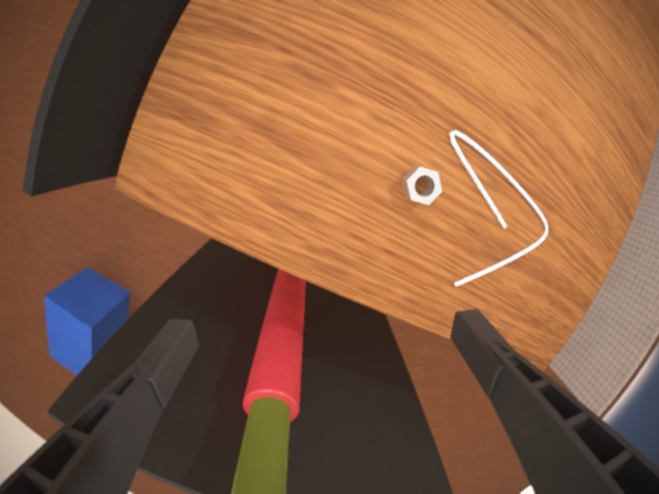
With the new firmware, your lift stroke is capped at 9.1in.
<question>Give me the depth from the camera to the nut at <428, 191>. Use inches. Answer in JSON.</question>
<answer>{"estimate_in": 12.9}</answer>
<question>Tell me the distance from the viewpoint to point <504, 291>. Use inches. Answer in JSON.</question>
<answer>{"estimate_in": 15.3}</answer>
